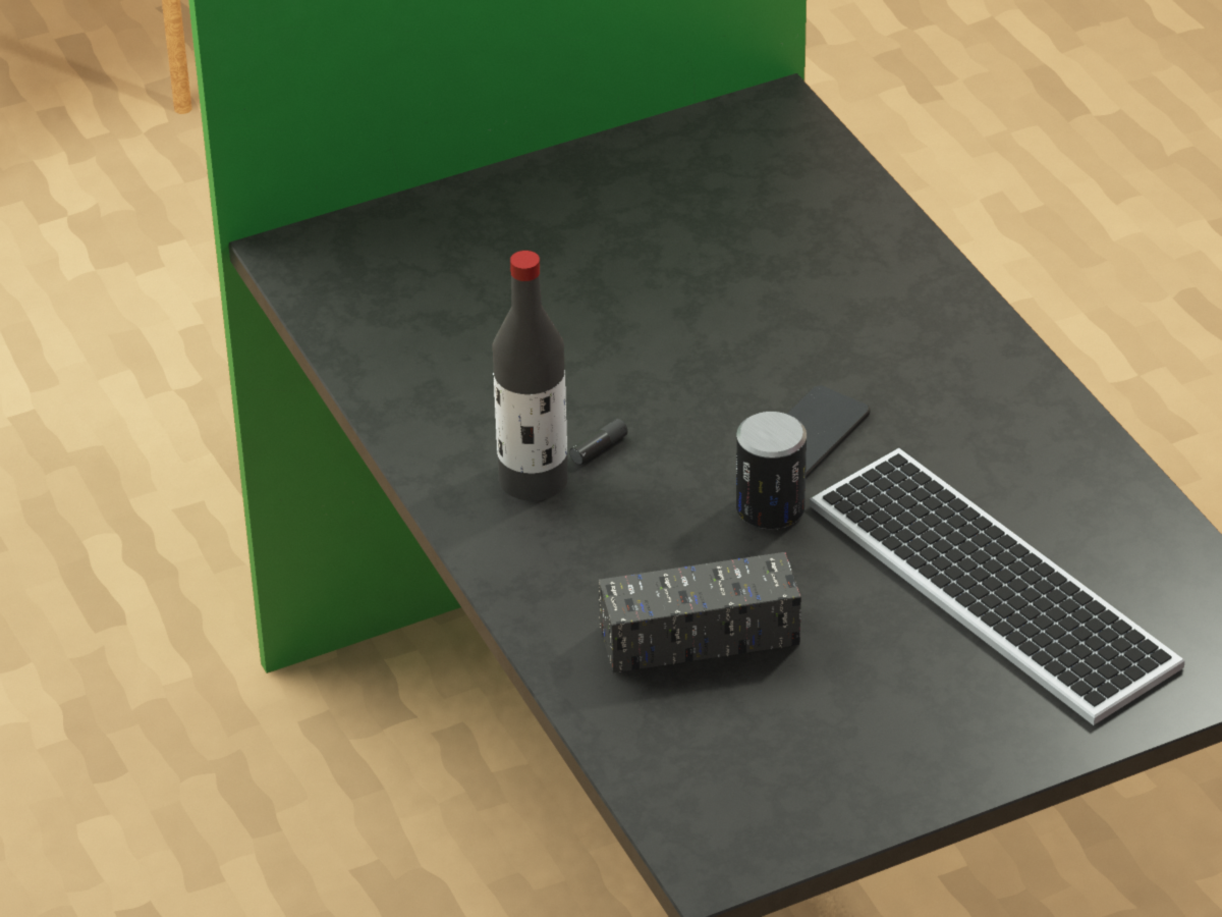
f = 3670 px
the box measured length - 21 cm
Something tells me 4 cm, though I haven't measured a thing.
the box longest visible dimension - 21 cm
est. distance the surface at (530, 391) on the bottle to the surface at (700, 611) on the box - 32 cm
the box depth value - 374 cm
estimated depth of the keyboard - 383 cm
